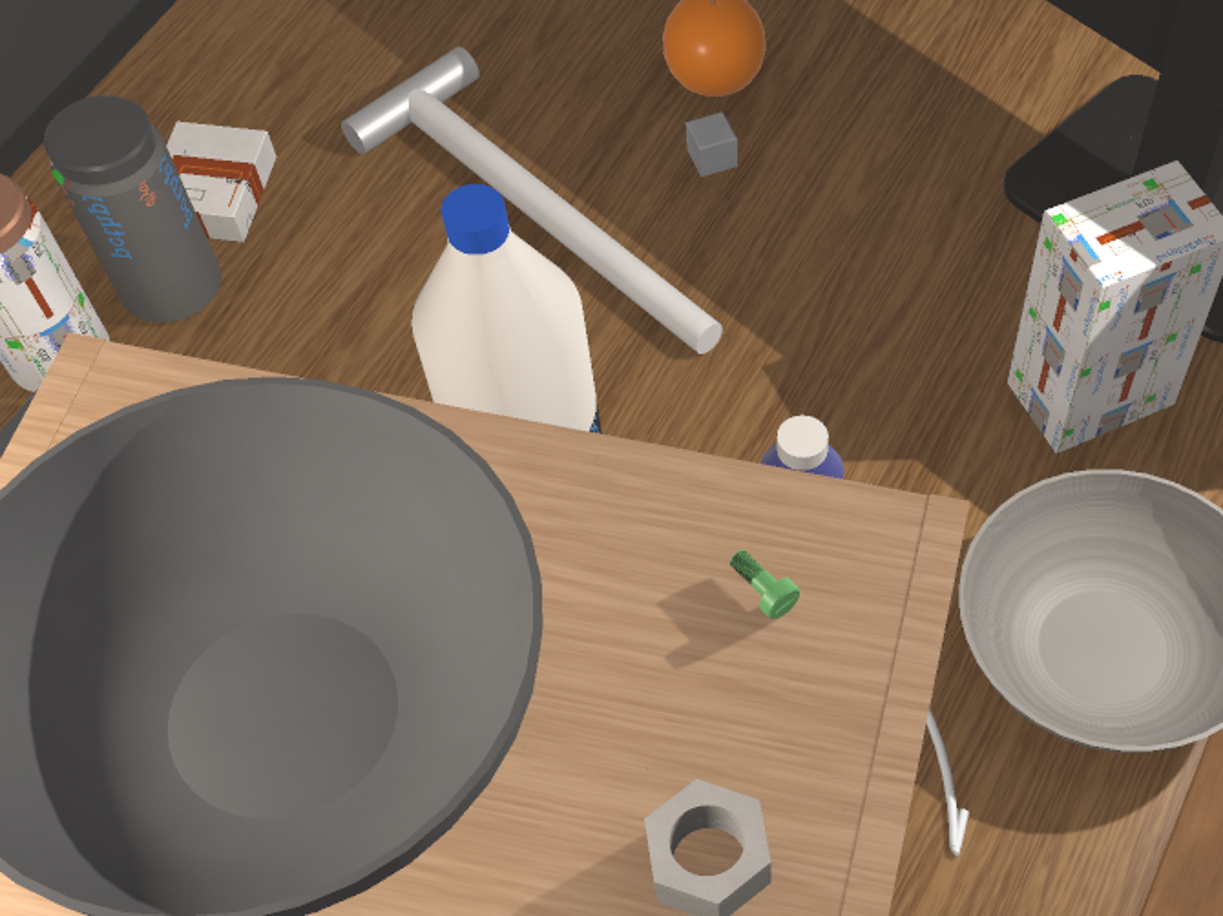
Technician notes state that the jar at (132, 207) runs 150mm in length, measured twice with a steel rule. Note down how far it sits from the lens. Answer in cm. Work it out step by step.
True span ≈ 15.0 cm (given)
Edges: (78, 100), (192, 314)
Span in pixels = √((192 − 78)² + (314 − 100)²) = 242 px
Focal length ≈ 1610 px
Depth = focal length × true span / span in pixels = 1610 × 15.0 / 242 = 99.8 cm
